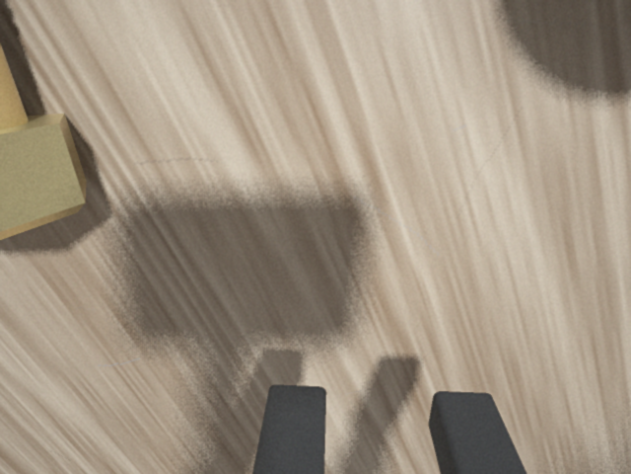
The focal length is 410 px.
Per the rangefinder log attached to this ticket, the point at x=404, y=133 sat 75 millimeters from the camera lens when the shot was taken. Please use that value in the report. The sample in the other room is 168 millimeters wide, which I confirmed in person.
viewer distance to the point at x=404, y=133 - 75 millimeters
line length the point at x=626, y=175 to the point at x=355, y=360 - 67 millimeters
